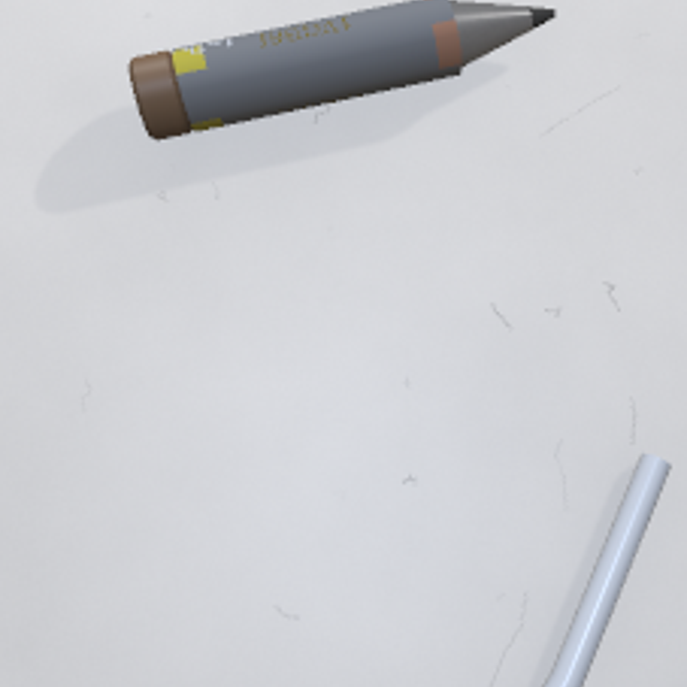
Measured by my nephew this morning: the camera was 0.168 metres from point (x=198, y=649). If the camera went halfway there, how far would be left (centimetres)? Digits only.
8.4
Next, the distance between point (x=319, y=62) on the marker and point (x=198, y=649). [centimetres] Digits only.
10.3
